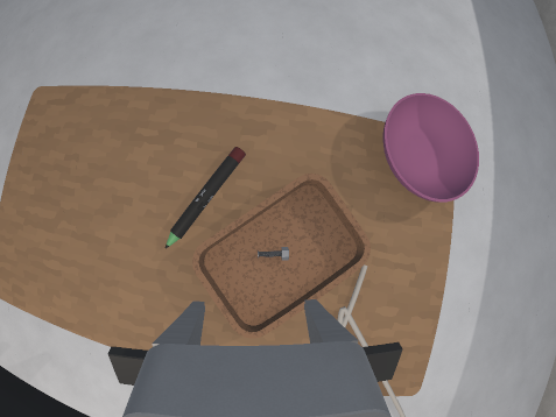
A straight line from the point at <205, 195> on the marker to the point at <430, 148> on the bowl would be 28.7 centimetres long.
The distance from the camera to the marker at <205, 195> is 33 centimetres.
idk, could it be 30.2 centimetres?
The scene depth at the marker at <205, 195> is 33 centimetres.
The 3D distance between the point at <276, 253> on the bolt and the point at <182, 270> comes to 10.9 centimetres.
